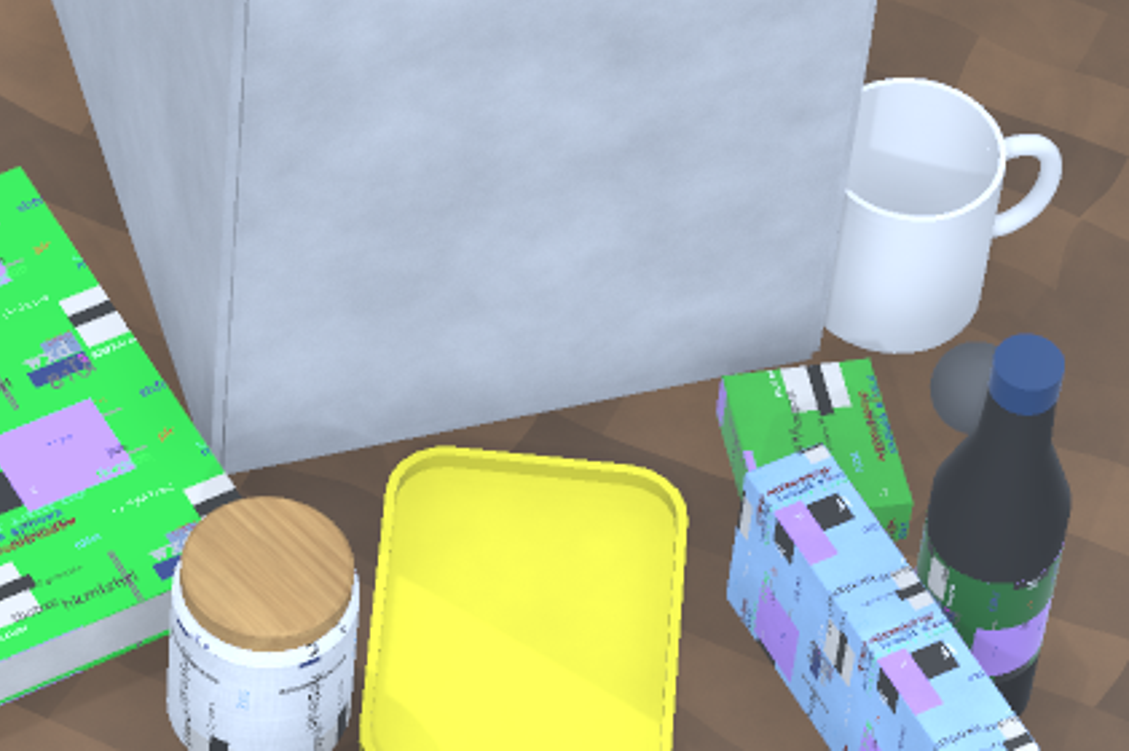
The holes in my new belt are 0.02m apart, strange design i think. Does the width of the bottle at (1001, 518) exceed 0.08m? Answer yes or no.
No.
